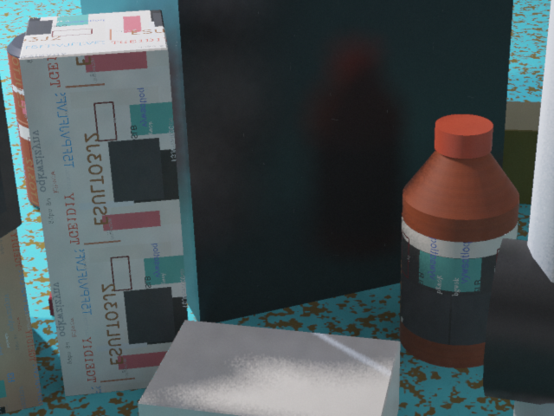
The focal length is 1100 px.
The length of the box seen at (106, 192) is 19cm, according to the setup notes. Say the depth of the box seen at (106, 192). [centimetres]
52cm
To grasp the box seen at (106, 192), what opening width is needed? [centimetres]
7cm
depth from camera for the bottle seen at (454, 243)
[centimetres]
55cm
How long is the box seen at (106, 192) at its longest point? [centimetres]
19cm
